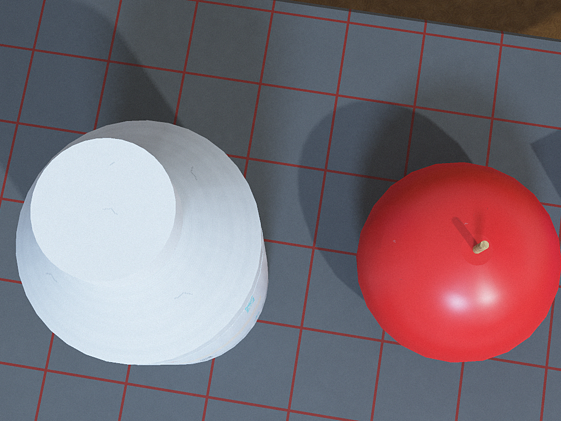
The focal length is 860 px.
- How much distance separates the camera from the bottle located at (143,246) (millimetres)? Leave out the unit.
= 174
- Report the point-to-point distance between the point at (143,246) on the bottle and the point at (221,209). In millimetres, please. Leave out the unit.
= 36
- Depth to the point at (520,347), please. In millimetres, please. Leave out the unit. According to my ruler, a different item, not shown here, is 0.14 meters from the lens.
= 312
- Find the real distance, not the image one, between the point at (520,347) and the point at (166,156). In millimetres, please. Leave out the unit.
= 169
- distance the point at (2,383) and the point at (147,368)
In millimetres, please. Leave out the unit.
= 53
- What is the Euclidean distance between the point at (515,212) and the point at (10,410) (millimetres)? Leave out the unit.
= 189
